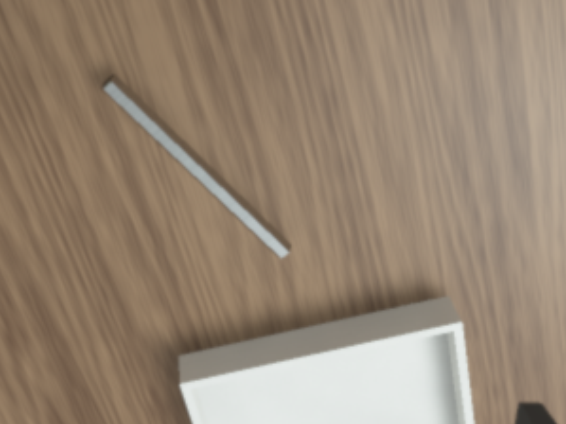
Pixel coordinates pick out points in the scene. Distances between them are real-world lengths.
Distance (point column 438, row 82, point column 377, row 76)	0.7 inches
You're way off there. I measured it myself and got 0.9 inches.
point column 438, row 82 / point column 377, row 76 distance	0.9 inches
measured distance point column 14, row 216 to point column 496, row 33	7.5 inches
